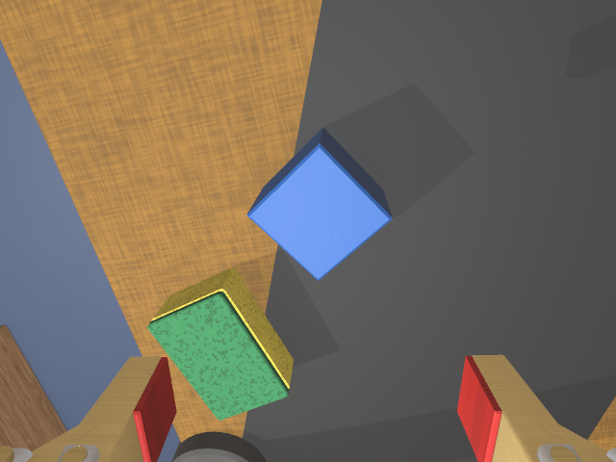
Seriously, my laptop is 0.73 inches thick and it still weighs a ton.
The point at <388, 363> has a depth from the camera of 12.9 inches.
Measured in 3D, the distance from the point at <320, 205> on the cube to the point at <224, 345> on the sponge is 5 inches.
